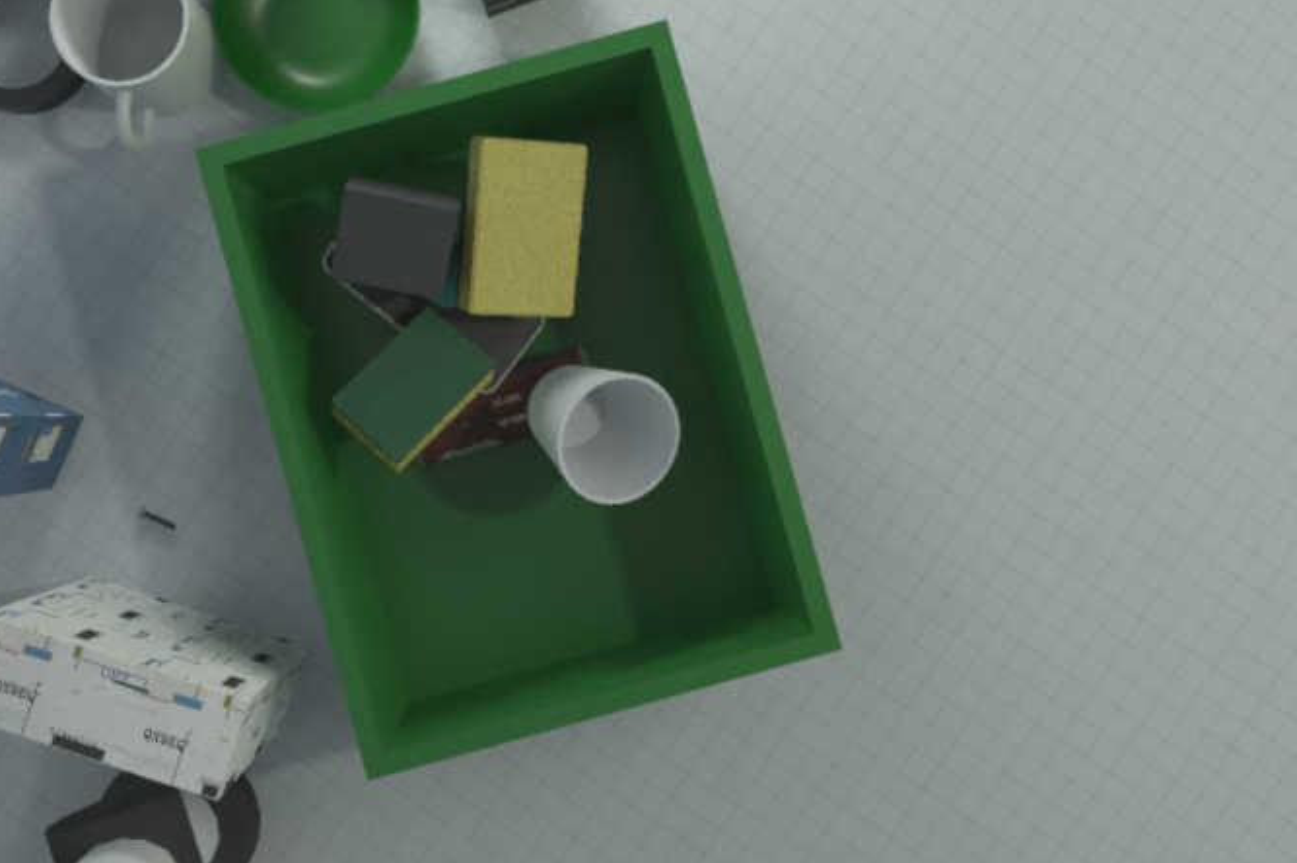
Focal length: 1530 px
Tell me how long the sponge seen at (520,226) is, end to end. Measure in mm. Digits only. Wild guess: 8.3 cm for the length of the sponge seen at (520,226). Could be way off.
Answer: 109
